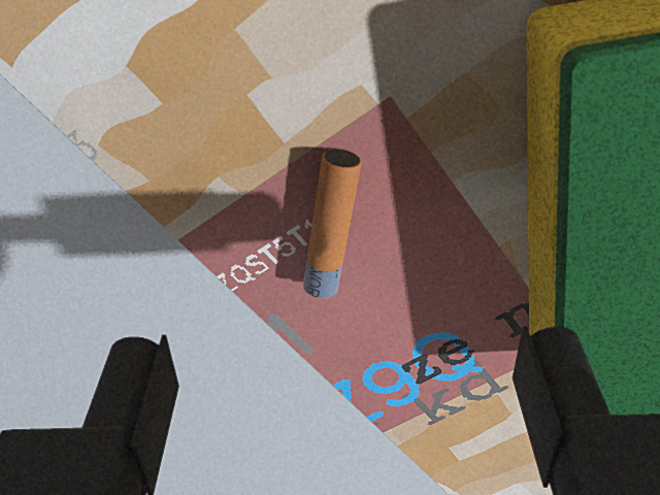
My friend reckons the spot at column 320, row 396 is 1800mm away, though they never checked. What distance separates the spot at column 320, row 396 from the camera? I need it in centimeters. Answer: 23.3
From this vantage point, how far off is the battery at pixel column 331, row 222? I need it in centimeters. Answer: 17.8
